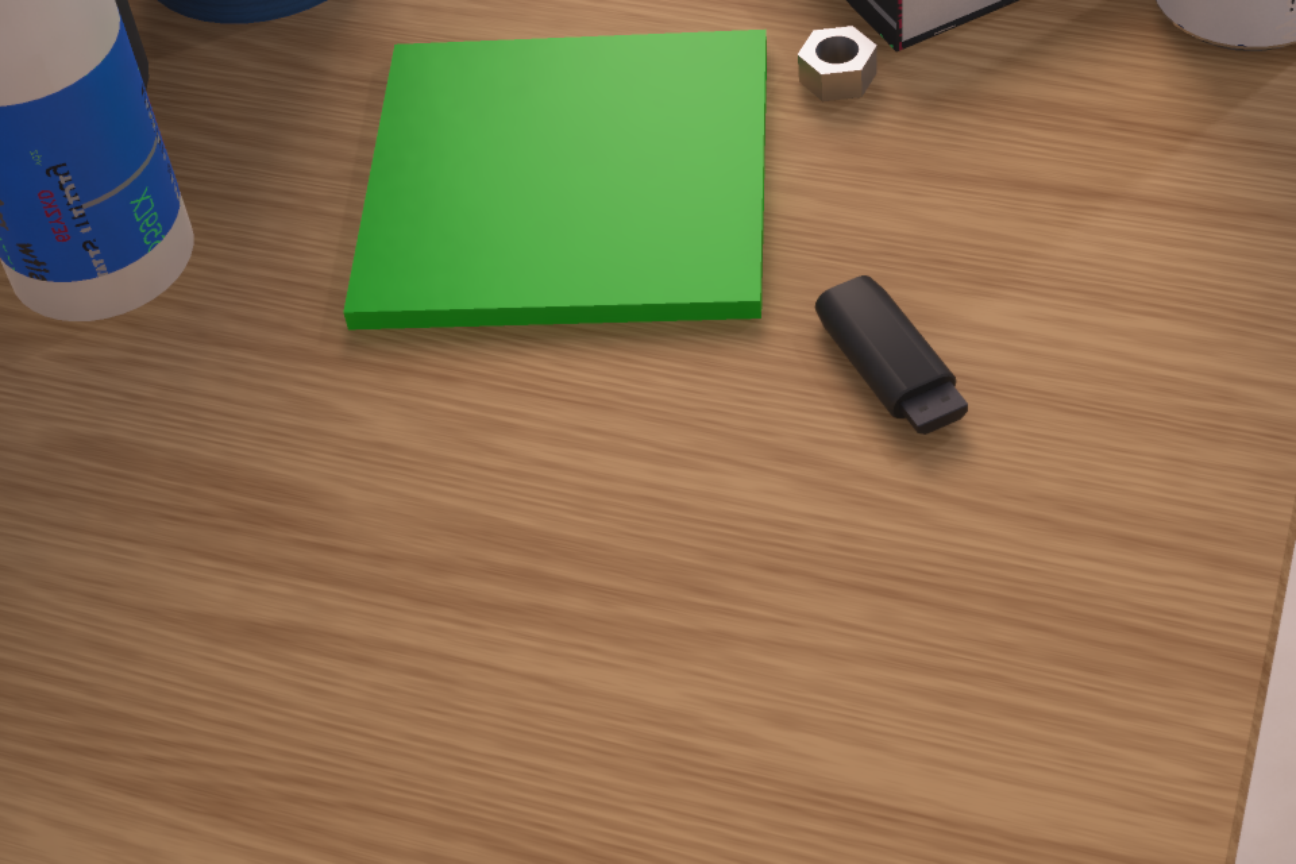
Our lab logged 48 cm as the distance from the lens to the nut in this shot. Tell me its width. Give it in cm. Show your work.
Depth = 48.0 cm, as given
Edges: (798, 68), (876, 59)
Apparent size = √((876 - 798)² + (68 - 59)²) = 79 px
Focal length ≈ 2210 px
Real size = depth × apparent size / focal length = 48.0 × 79 / 2210 = 1.7 cm
